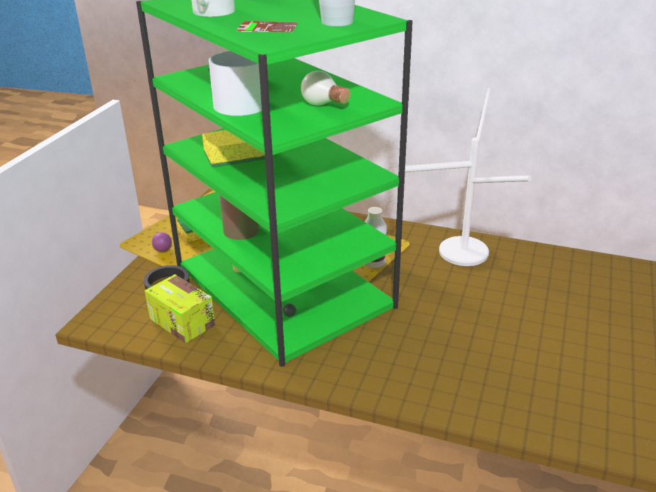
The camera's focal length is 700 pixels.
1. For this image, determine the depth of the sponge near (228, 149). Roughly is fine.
128 cm
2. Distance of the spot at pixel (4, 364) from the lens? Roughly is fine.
157 cm
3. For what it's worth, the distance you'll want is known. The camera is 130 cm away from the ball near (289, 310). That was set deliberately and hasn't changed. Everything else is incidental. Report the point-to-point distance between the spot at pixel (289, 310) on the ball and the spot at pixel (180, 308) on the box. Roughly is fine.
20 cm
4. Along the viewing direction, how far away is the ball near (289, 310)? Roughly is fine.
130 cm
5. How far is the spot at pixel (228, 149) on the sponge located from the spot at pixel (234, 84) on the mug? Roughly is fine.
18 cm
